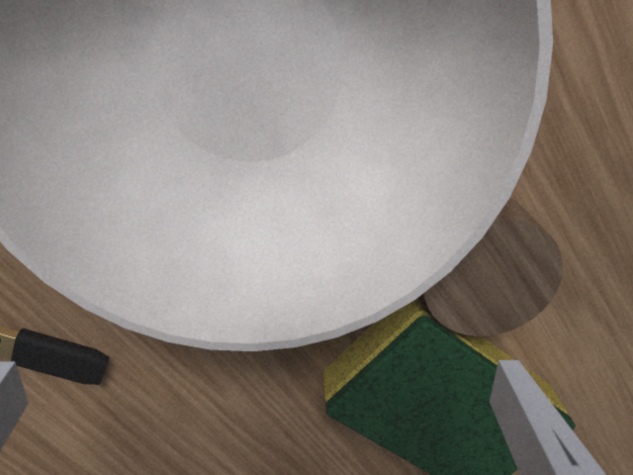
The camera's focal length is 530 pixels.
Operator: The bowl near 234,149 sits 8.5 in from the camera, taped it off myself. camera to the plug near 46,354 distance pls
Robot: 10 in
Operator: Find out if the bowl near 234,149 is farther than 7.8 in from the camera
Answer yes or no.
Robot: yes
